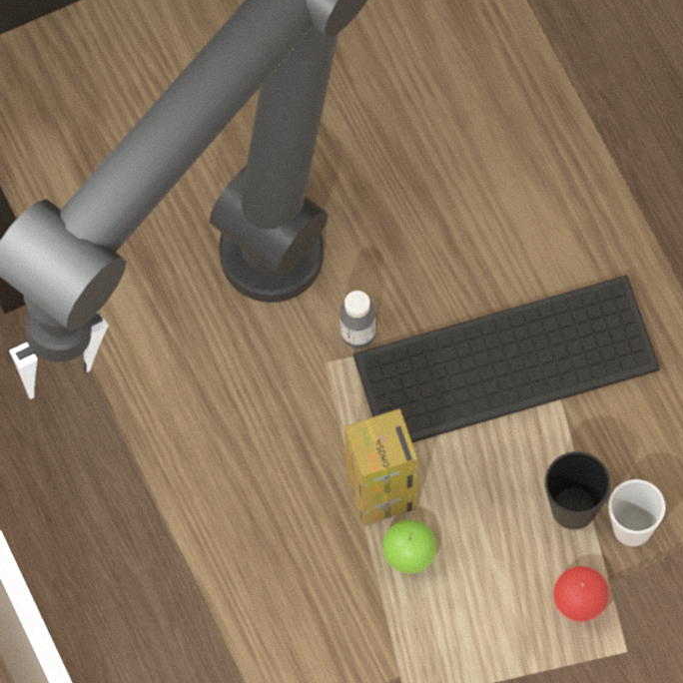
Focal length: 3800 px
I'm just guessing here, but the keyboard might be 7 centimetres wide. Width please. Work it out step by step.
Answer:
Distance from the camera ≈ 469.9 cm
Edges: (492, 314), (520, 411)
Apparent size = √((520 - 492)² + (411 - 314)²) = 101 px
True size = distance from the camera × apparent size / focal length = 469.9 × 101 / 3800 = 12.5 cm
